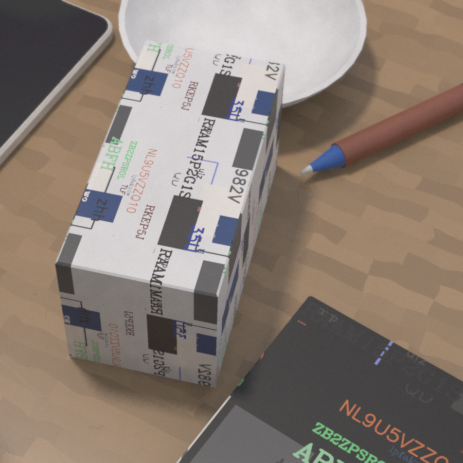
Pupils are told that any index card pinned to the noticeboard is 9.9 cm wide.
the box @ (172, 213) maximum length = 14.2 cm
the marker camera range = 57.4 cm
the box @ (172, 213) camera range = 46.8 cm
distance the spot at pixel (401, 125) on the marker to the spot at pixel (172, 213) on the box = 15.7 cm
